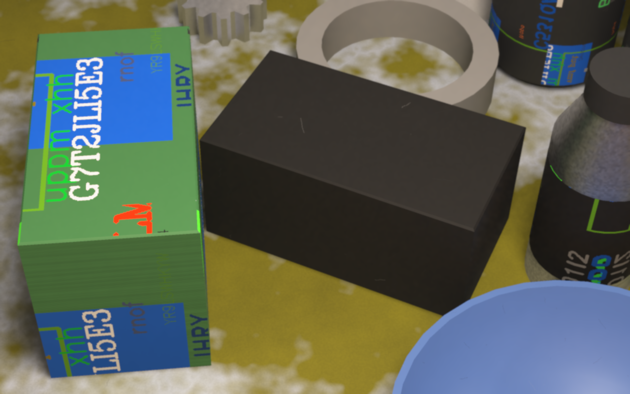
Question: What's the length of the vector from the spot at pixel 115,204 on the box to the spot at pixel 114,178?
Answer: Roughly 0.013 metres

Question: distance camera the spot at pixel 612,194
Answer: Roughly 0.443 metres

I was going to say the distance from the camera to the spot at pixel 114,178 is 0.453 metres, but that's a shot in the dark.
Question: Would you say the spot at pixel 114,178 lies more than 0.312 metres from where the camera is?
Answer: Yes

